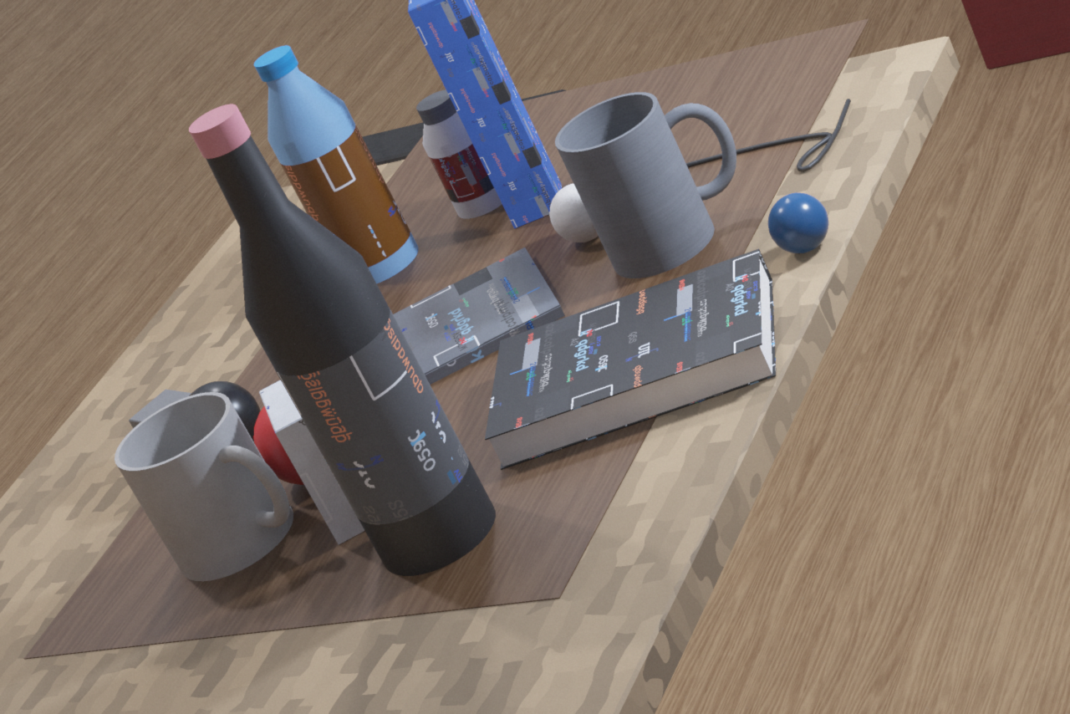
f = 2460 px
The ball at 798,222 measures 0.04 metres across.
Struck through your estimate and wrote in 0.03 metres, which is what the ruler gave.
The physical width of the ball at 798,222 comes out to 0.03 metres.
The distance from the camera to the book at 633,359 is 1.18 metres.
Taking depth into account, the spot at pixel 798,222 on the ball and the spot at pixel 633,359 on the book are 0.12 metres apart.
